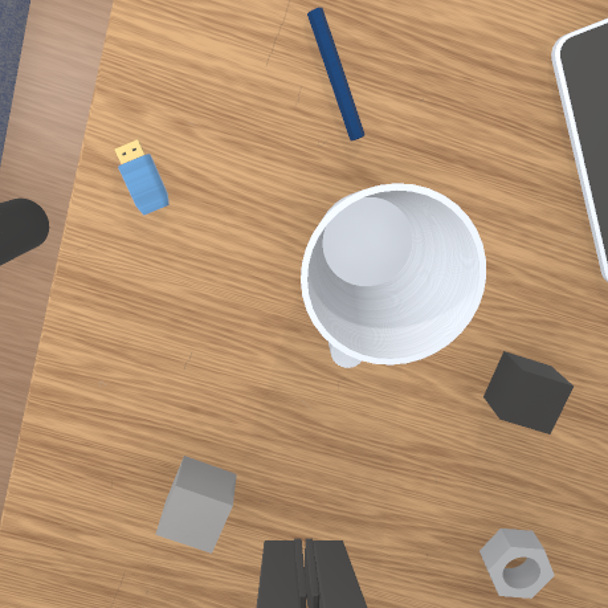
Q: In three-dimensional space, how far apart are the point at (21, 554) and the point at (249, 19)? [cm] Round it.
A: Around 37 cm.
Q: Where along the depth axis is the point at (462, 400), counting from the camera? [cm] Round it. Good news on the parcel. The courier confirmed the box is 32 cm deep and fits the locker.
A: I'd say 41 cm.
